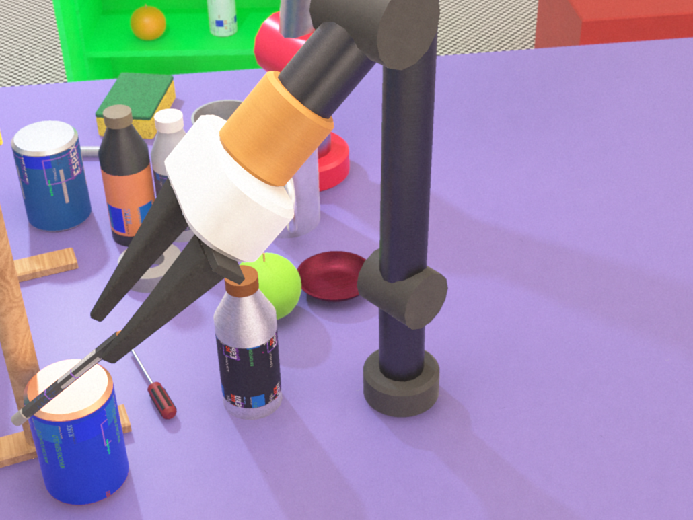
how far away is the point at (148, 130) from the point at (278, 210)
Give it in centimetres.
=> Around 80.8 cm
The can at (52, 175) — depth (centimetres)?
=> Around 128 cm
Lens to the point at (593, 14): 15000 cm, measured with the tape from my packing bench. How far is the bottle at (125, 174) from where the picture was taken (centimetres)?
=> Around 124.5 cm
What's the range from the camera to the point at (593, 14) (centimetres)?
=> Roughly 274.8 cm. The 15000 cm figure must have the wrong number or unit.
